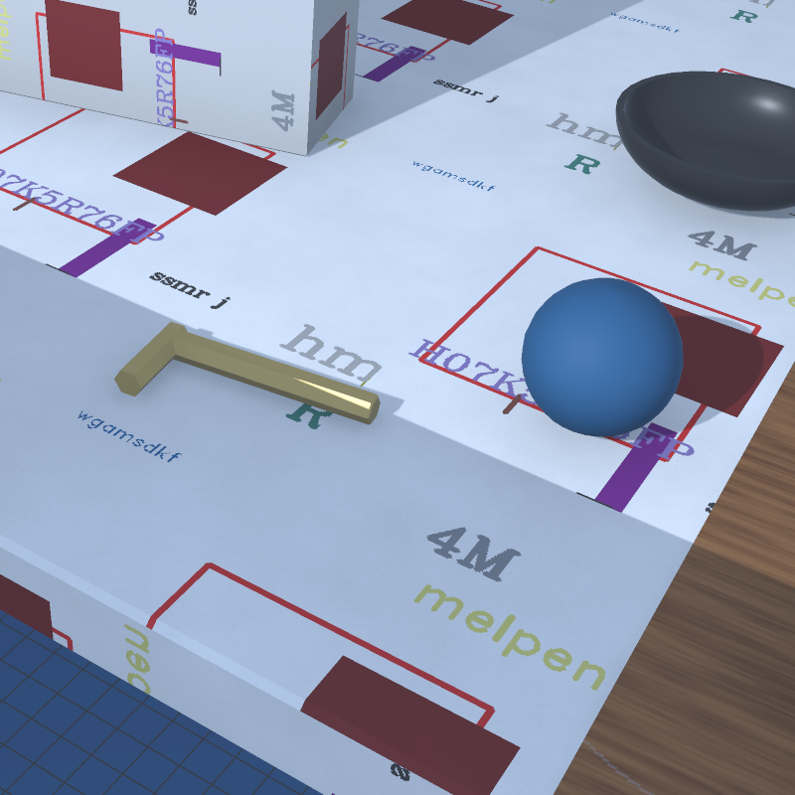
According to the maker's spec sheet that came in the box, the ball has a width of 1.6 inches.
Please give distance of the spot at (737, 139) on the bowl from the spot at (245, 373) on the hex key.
9.3 inches
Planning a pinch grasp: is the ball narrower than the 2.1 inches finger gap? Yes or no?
yes
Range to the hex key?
14.6 inches
